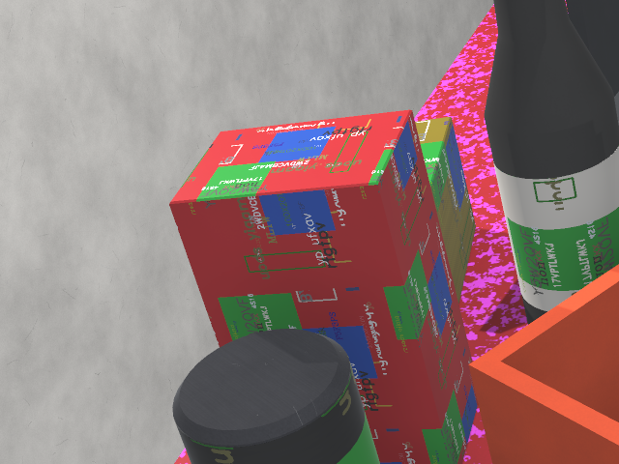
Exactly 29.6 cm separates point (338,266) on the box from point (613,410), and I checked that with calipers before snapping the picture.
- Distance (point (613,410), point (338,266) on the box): 29.6 cm
